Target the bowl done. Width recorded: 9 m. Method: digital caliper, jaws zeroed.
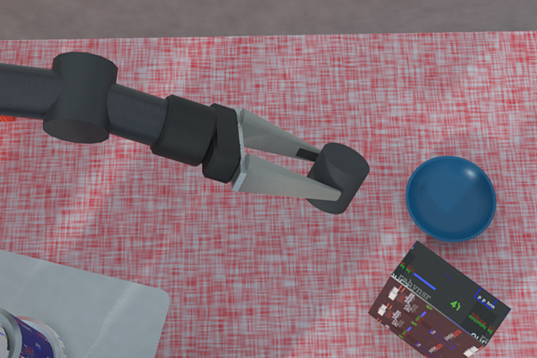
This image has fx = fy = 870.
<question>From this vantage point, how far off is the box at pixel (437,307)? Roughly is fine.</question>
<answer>70 cm</answer>
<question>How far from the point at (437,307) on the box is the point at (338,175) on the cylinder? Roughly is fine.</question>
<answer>15 cm</answer>
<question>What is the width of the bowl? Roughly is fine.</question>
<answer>9 m can't be right. It looks like about 9 cm.</answer>
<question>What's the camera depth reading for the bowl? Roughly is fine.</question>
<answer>90 cm</answer>
